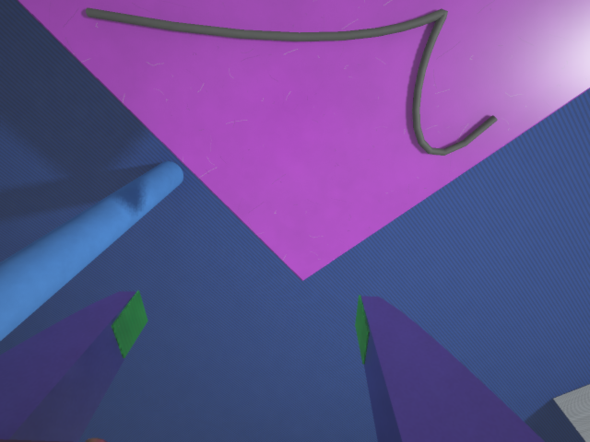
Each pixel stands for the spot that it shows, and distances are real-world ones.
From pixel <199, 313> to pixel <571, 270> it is 1.479 meters.
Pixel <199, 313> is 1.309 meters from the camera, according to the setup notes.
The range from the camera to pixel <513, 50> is 0.256 meters.
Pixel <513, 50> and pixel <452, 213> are 0.9 meters apart.
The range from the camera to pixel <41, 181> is 1.068 meters.
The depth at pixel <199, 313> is 1.309 meters.
